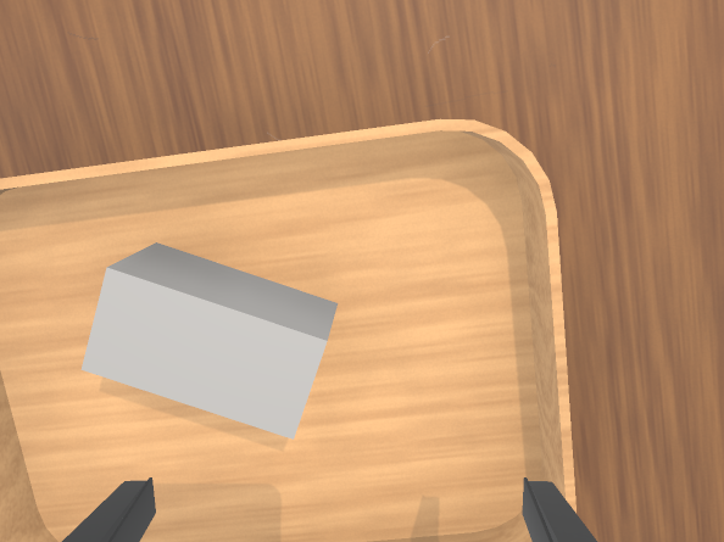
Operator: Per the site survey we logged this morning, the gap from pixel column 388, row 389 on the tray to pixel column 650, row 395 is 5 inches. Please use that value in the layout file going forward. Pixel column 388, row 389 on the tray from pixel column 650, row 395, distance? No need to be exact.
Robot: 5 inches.
